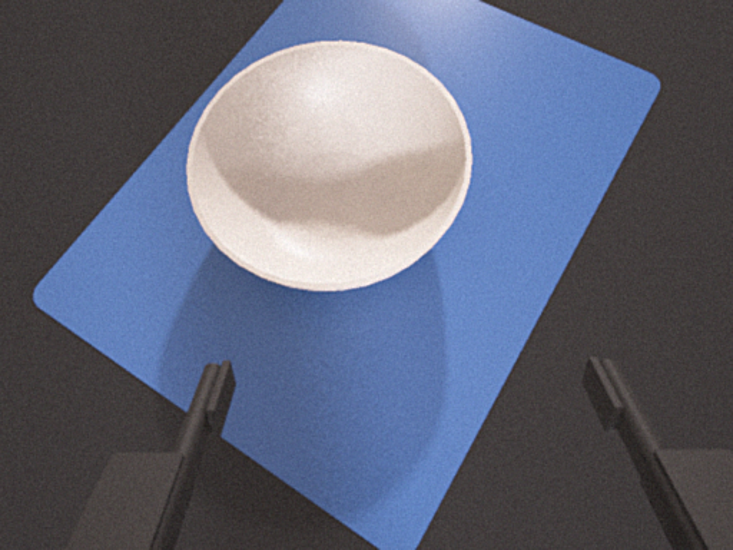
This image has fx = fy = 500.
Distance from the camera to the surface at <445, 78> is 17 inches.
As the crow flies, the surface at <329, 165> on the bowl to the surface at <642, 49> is 11.5 inches.
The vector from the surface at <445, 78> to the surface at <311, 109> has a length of 4.8 inches.
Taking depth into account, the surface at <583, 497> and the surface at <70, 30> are 22.7 inches apart.
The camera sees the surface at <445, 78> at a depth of 17 inches.
